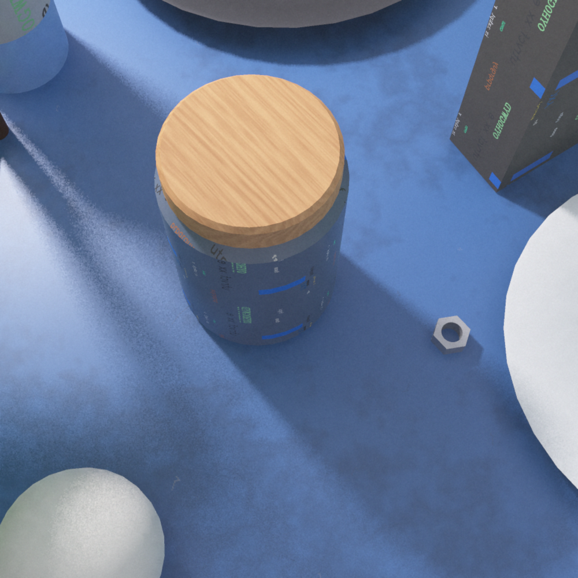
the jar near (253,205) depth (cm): 29.2
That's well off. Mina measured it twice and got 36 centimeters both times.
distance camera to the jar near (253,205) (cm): 36
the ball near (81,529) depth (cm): 36.4
